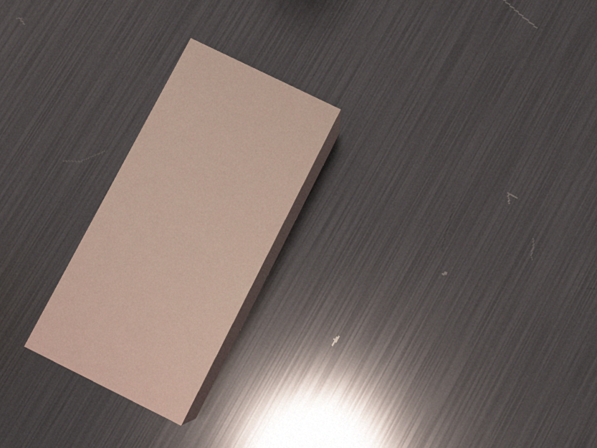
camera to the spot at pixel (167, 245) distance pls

23.5 cm

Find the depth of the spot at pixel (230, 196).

23.7 cm

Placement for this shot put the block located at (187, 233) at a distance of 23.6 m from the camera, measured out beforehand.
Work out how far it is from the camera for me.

That 23.6 m doesn't fit this picture. I'd estimate 23.6 cm.

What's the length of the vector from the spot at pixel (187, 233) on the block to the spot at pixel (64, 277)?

3.7 cm

